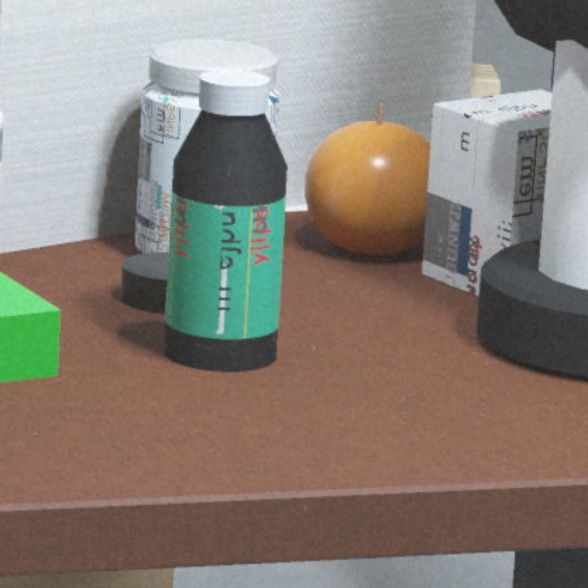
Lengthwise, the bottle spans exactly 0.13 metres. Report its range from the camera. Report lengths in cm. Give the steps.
Actual span = 13.0 cm (from the question)
Opposite edges: (219, 371), (234, 71)
Apparent span = √((234 - 219)² + (371 - 71)²) = 300 px
Focal length ≈ 3650 px
Depth = focal length × actual span / apparent span = 3650 × 13.0 / 300 = 158.2 cm
